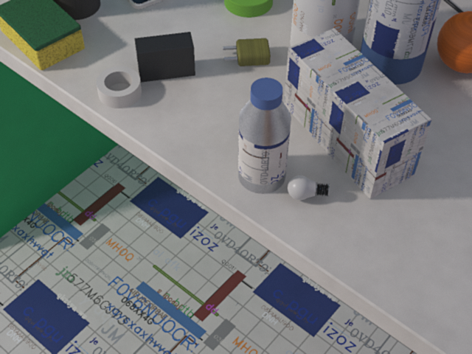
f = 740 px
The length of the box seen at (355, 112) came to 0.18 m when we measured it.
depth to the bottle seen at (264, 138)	0.688 m
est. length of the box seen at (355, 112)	0.18 m
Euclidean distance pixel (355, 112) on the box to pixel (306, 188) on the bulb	0.089 m
